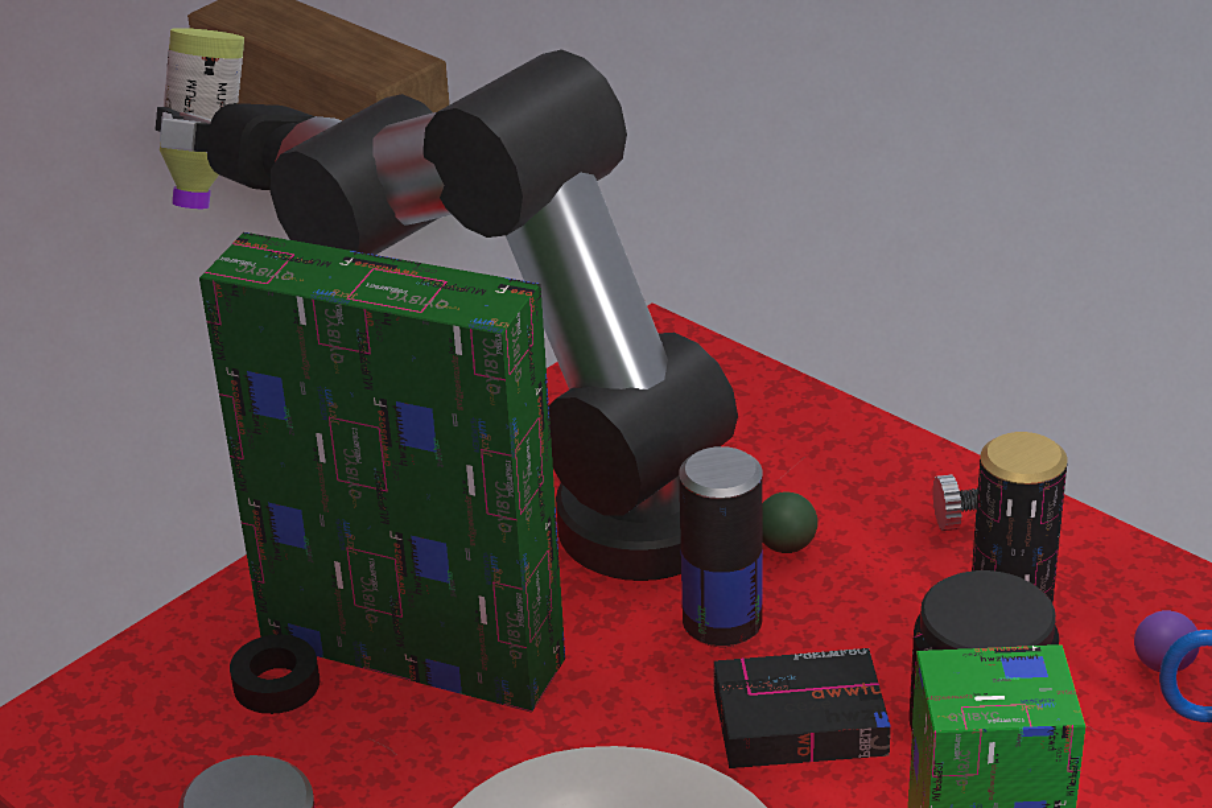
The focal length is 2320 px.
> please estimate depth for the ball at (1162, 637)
1.46 metres
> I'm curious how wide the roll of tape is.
0.06 metres
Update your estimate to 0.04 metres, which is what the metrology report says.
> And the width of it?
0.04 metres
